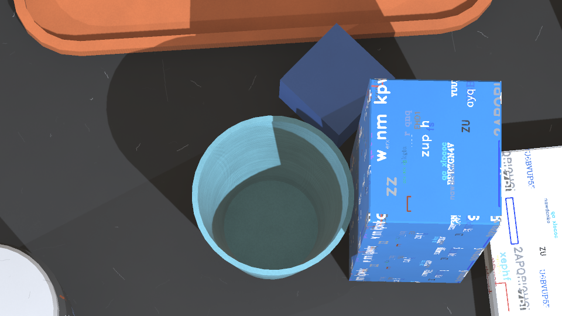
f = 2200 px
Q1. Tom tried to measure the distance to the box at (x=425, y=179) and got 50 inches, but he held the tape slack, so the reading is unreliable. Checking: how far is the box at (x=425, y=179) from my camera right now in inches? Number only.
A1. 42.1

